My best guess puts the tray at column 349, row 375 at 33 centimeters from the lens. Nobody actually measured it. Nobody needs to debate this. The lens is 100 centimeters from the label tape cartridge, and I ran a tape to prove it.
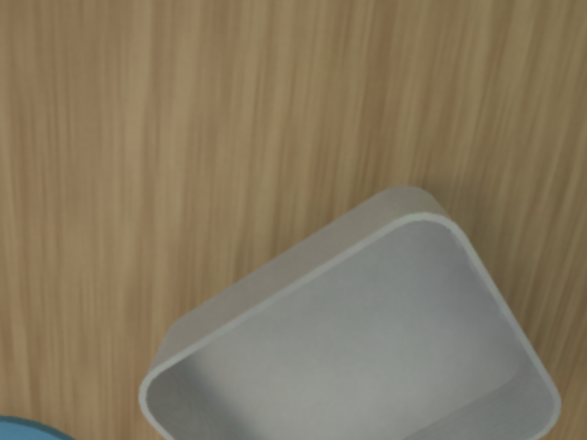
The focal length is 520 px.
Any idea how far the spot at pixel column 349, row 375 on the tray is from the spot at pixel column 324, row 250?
7.1 centimeters

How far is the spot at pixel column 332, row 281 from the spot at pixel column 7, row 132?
13.2 centimeters

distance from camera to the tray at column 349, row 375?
22.2 centimeters

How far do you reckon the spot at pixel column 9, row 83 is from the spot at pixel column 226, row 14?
8 centimeters

